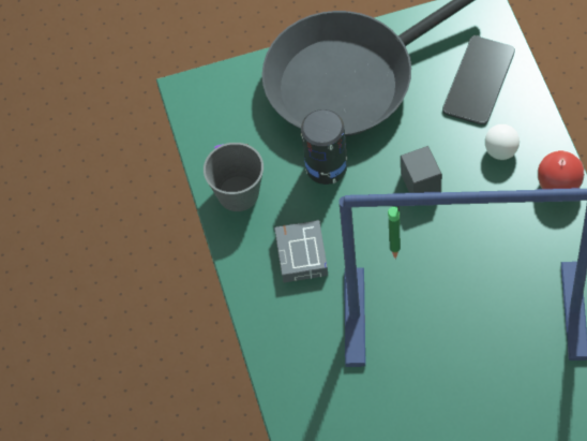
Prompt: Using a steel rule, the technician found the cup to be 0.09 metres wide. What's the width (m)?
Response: 0.09 m wide.

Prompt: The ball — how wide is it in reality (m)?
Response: 0.05 m

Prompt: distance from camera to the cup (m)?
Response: Depth: 2.65 m.

